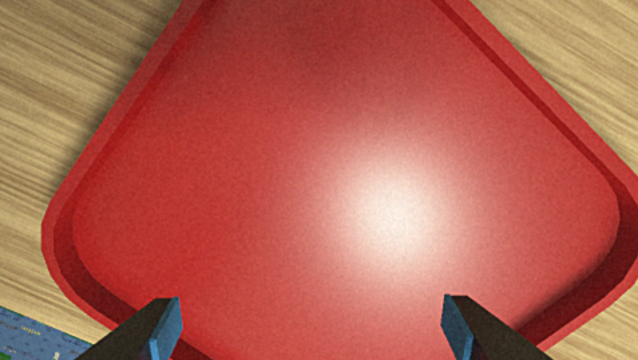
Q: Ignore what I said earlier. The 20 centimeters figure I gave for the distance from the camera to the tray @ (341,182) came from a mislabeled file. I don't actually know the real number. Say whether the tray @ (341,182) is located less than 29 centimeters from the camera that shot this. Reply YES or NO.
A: YES.
